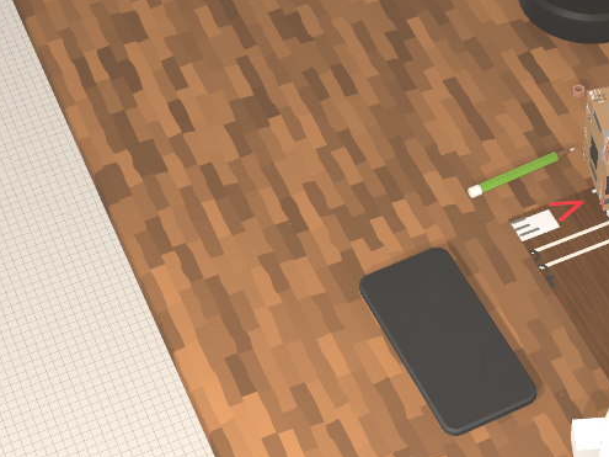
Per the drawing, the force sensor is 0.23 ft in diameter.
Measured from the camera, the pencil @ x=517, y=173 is 4.8 ft away.
